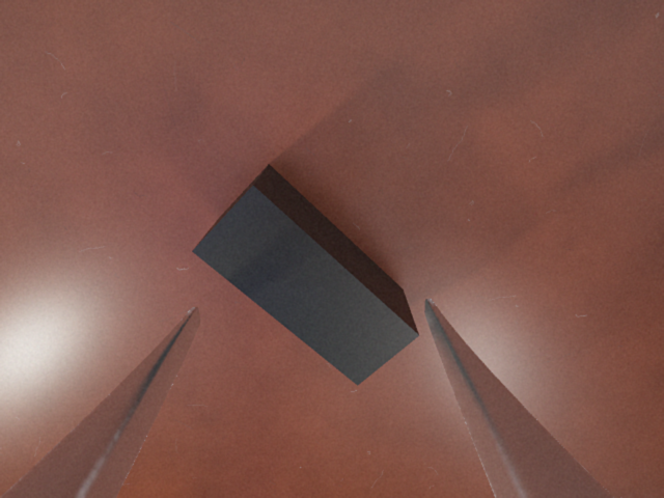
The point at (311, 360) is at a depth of 0.227 m.
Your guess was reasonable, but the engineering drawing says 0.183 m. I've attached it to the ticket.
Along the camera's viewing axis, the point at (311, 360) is 0.183 m out.
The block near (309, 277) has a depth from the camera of 0.131 m.
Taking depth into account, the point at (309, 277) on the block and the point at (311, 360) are 0.065 m apart.
